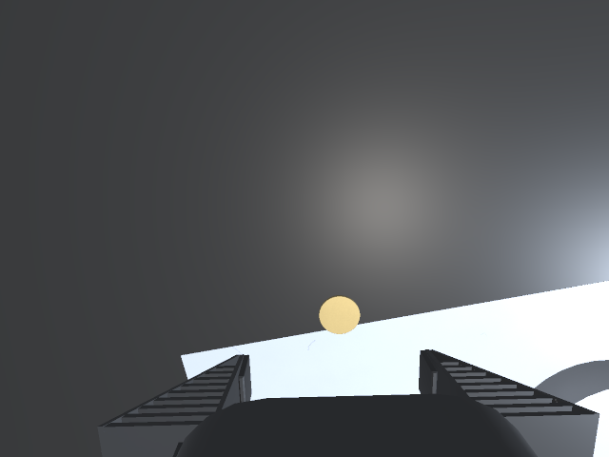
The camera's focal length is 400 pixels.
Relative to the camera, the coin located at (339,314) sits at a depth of 23cm.
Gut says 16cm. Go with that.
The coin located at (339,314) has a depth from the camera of 23cm.
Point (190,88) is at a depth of 21cm.
